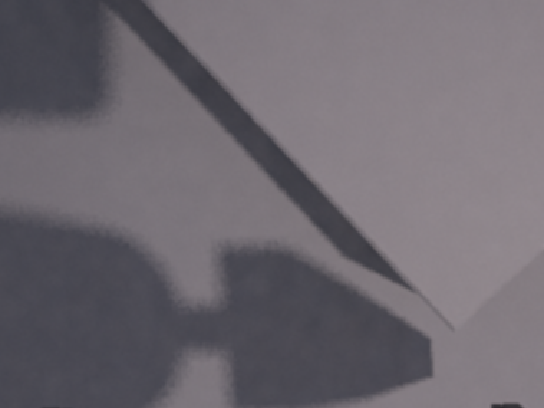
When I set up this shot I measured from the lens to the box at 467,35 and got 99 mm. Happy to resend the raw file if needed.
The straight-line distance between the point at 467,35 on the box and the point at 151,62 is 84 mm.
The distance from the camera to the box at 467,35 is 99 mm.
